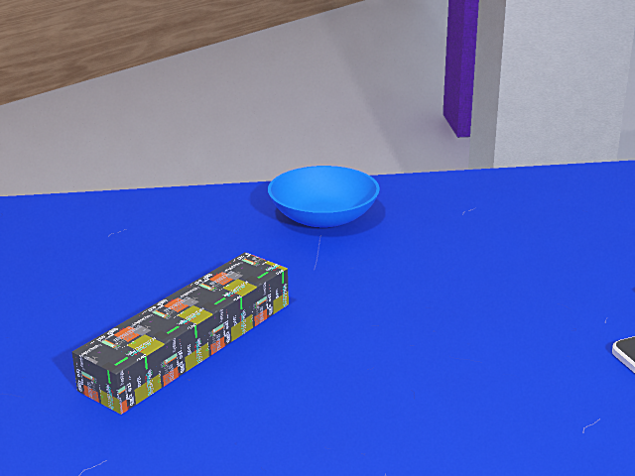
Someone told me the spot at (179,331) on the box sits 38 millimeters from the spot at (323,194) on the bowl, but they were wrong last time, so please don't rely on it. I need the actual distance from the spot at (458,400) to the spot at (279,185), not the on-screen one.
347 millimeters
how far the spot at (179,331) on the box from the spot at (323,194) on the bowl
314 millimeters
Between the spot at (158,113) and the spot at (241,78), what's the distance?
440 millimeters
